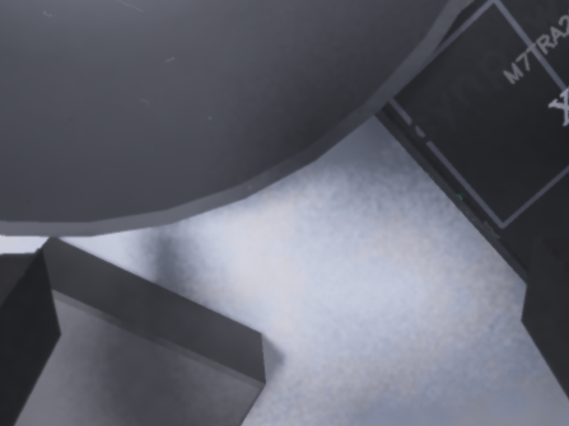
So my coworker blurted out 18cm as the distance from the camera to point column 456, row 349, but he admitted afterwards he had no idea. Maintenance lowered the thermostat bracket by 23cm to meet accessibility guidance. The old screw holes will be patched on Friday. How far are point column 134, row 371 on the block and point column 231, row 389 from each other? They're about 2.5cm apart.
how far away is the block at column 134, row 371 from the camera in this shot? Roughly 15.6cm.
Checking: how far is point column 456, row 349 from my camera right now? Roughly 19.8cm from the viewpoint.
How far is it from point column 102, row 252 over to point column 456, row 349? Somewhere around 11.4cm.
